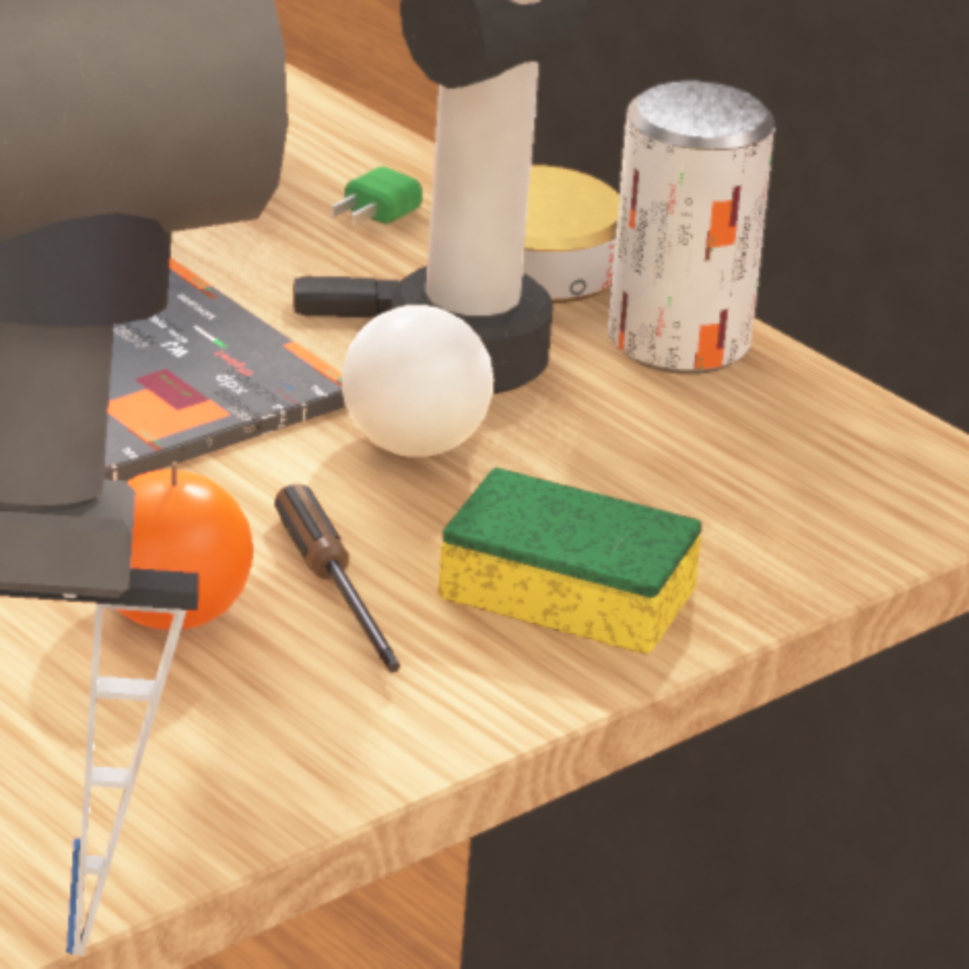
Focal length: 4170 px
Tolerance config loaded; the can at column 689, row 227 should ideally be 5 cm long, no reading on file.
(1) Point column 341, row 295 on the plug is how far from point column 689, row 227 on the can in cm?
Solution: Around 17 cm.
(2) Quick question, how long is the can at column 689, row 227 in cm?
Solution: Around 13 cm.
